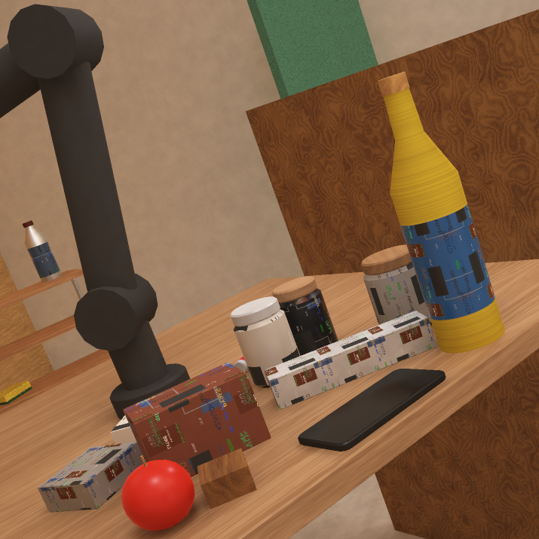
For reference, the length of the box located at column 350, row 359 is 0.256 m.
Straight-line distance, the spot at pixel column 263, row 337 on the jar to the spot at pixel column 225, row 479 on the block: 0.366 m.
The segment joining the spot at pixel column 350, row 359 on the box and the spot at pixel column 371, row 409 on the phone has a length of 0.166 m.
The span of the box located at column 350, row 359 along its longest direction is 0.256 m.
